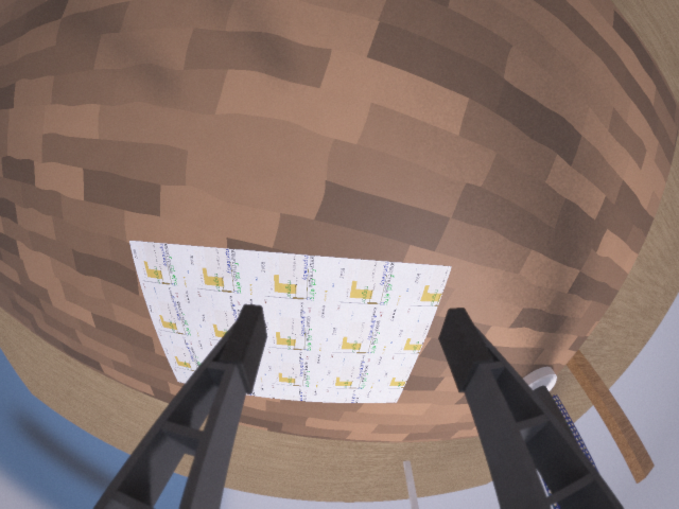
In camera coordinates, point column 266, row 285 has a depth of 23 cm.
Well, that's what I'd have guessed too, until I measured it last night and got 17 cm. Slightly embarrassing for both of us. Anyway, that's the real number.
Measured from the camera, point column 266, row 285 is 17 cm away.
